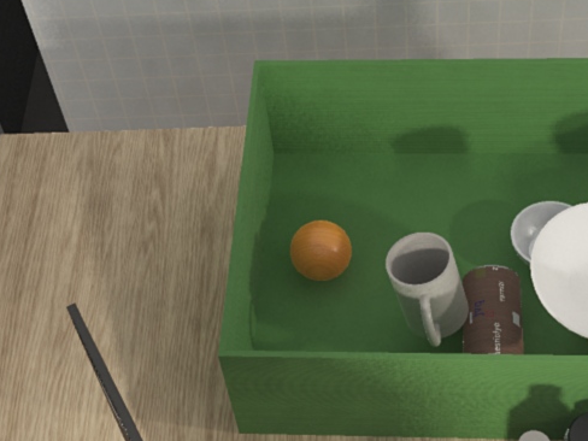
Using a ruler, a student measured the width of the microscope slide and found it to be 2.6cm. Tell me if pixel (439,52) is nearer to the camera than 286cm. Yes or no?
Yes
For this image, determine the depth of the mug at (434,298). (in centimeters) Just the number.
131
